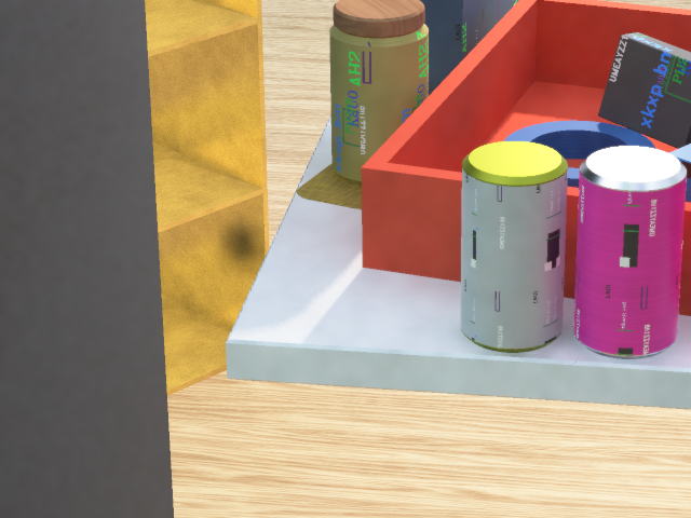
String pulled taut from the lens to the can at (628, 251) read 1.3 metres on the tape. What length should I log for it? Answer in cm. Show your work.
Depth = 130.0 cm (your figure)
Edges: (626, 359), (634, 146)
Size in the image = √((634 − 626)² + (359 − 146)²) = 213 px
Focal length ≈ 2100 px
True size = depth × size in the image / focal length = 130.0 × 213 / 2100 = 13.2 cm
